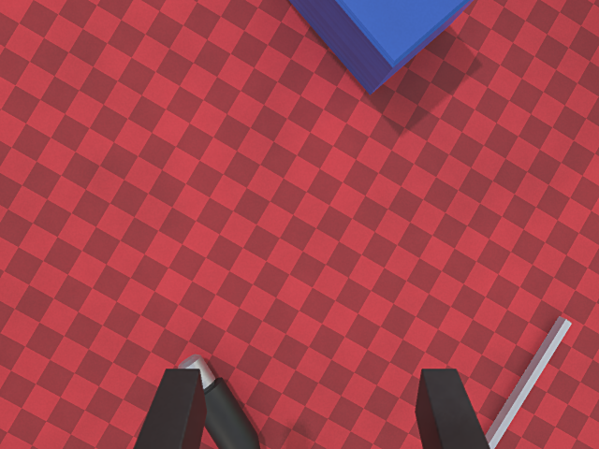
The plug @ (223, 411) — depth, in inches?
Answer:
roughly 7.6 inches
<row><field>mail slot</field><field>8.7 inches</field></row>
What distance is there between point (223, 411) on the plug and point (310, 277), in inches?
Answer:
roughly 2.5 inches
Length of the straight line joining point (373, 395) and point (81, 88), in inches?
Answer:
roughly 6.9 inches
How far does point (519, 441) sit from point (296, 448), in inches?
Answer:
roughly 3.8 inches
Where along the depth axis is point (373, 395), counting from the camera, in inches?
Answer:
roughly 8.4 inches
